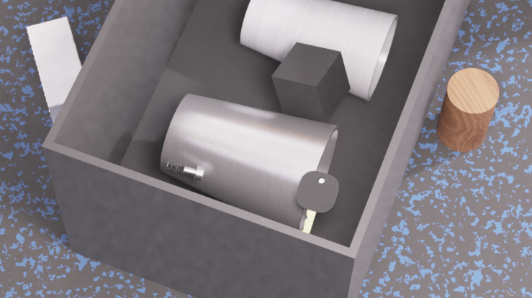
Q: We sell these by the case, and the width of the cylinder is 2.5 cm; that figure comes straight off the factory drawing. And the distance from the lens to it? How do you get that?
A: Real span = 2.5 cm (given)
Endpoints: (443, 103), (491, 116)
Span in pixels = √((491 − 443)² + (116 − 103)²) = 50 px
Focal length ≈ 1440 px
Distance from the camera = focal length × real span ÷ span in pixels = 1440 × 2.5 ÷ 50 = 72.0 cm
